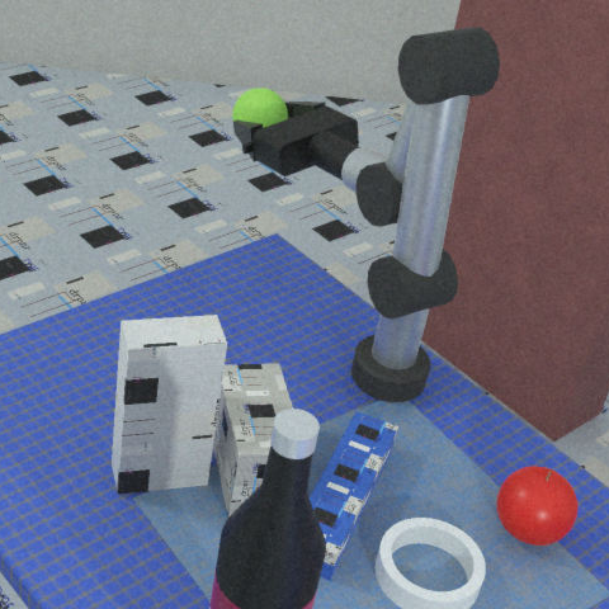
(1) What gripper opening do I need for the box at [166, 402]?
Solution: around 3.7 inches
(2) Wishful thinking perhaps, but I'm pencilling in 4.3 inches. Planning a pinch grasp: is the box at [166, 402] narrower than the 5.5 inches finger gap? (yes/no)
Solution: yes
